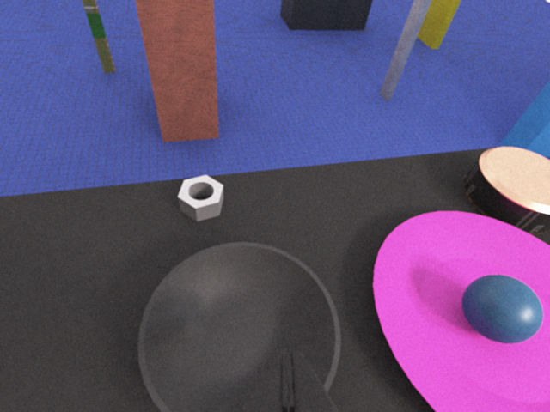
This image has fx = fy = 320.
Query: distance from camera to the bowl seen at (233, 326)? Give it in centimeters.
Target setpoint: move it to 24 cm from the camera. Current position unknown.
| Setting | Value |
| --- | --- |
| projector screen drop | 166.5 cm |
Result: 20.4
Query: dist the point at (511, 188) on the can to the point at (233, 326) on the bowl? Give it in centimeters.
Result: 25.2
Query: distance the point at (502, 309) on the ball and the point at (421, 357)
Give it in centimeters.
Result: 5.5
